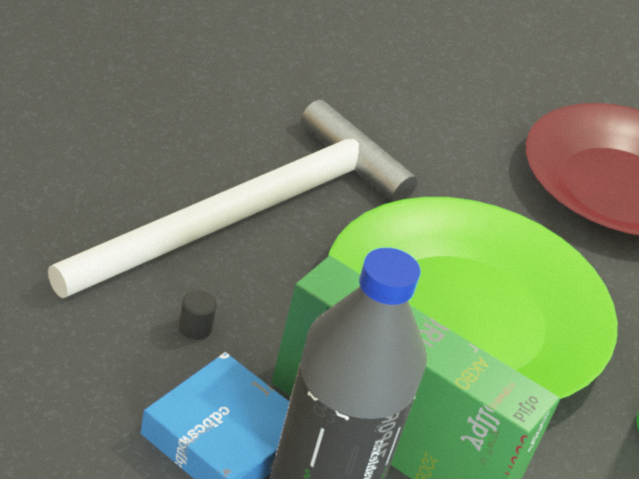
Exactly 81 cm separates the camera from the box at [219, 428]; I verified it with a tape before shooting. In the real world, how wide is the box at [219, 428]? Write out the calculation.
Distance from the camera = 81.0 cm (from the question)
Edges: (178, 386), (272, 466)
Span in pixels = √((272 − 178)² + (466 − 386)²) = 123 px
Focal length ≈ 1370 px
Real span = distance from the camera × span in pixels / focal length = 81.0 × 123 / 1370 = 7.3 cm
